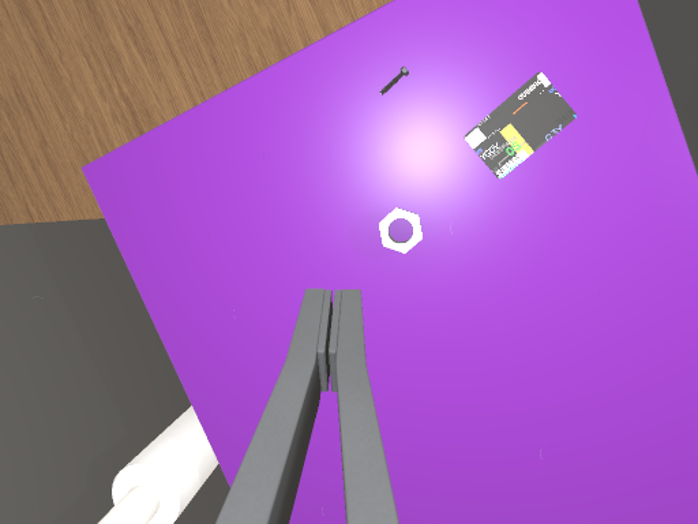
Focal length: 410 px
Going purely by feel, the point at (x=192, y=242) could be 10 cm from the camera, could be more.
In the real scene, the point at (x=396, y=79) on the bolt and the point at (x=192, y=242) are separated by 27.1 cm, point to point.
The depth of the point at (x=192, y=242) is 45.3 cm.
